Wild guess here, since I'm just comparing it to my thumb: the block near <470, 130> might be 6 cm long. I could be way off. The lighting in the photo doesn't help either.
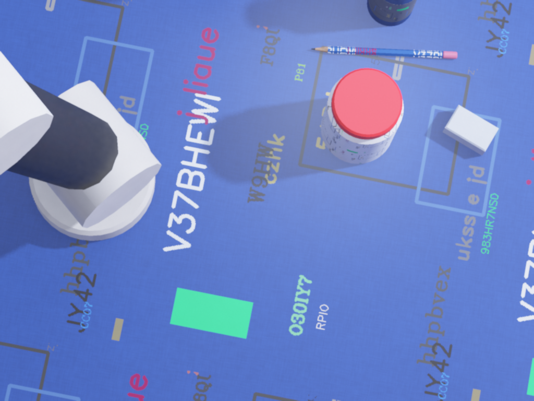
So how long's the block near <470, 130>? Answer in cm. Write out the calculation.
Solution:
Depth ≈ 194.0 cm
Endpoints: (450, 118), (490, 142)
Apparent size = √((490 − 450)² + (142 − 118)²) = 47 px
Focal length ≈ 1990 px
Real size = depth × apparent size / focal length = 194.0 × 47 / 1990 = 4.6 cm
